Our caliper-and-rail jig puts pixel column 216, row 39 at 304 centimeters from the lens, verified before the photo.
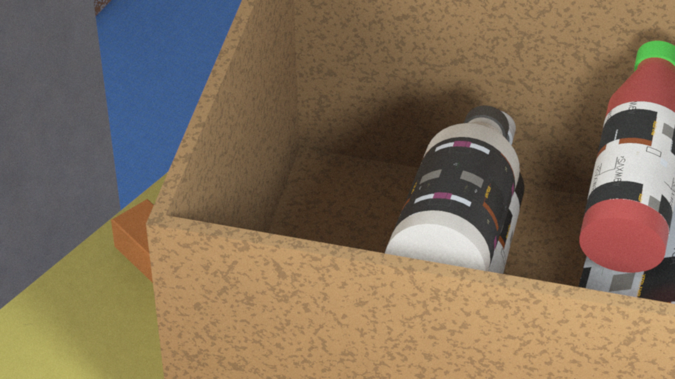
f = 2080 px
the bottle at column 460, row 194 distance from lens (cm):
126
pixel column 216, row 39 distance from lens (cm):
304
